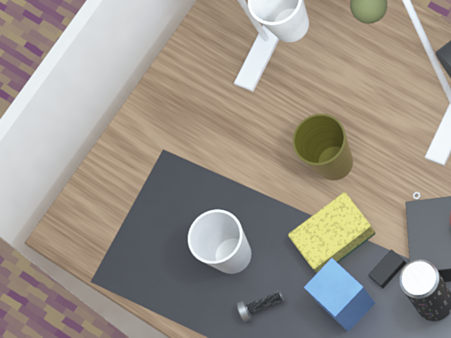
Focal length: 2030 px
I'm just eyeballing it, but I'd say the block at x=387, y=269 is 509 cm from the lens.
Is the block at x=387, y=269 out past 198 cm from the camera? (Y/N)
Y
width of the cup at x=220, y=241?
9 cm
